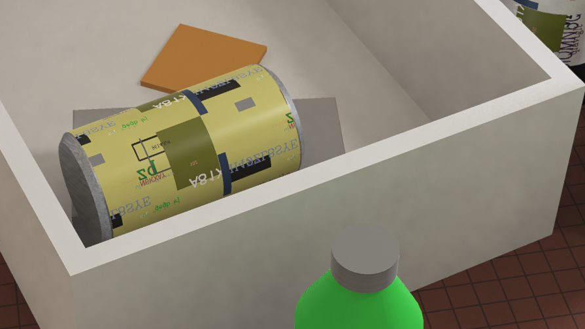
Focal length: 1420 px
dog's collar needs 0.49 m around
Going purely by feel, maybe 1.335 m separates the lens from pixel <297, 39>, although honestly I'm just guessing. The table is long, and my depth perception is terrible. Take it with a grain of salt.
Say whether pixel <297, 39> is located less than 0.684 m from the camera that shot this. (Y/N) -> N
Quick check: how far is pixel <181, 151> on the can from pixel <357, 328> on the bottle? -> Close to 0.162 m.
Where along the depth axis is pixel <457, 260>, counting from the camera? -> The depth is 0.828 m.
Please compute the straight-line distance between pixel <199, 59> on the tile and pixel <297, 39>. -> Roughly 0.072 m in a straight line.
